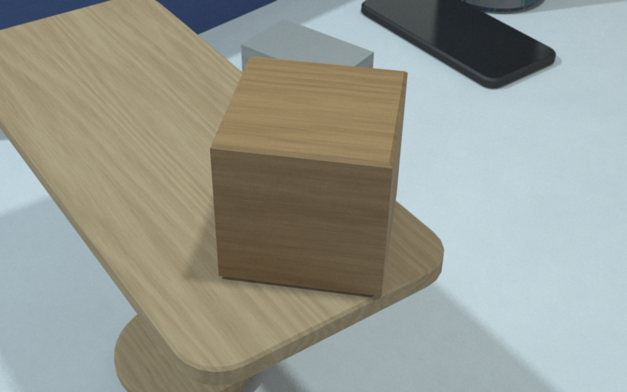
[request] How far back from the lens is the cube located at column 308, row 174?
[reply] 25.6 centimeters
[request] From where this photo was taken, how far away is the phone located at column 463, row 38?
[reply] 65.6 centimeters
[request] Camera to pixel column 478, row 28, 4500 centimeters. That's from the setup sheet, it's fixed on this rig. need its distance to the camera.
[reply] It looks closer to 66.8 centimeters, so I'd double-check that 4500 centimeters.
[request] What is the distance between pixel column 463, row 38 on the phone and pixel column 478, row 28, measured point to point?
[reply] 2.1 centimeters
